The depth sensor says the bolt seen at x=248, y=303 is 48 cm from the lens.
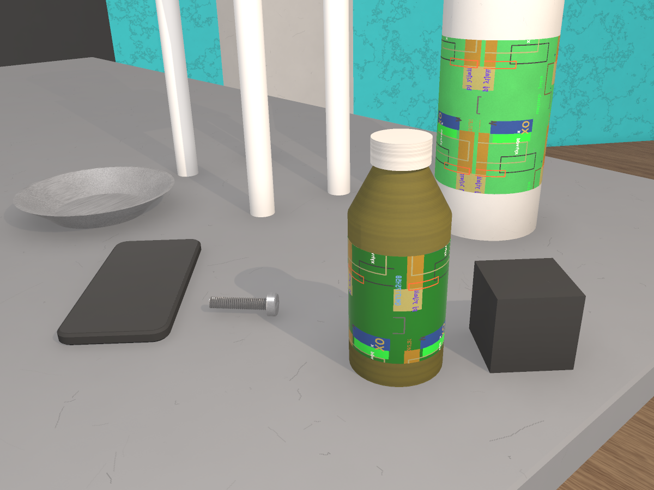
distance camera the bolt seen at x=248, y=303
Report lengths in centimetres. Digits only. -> 48
